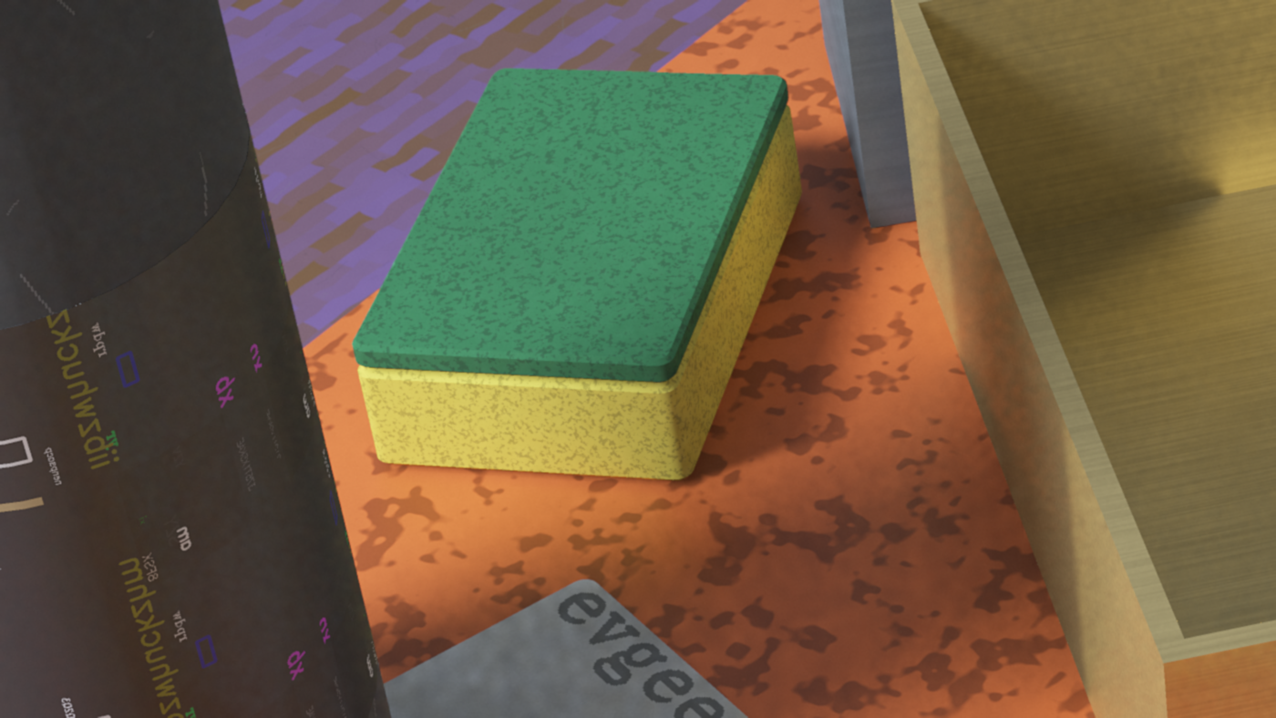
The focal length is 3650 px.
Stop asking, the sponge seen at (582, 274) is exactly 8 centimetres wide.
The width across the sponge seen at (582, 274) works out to 8 centimetres.
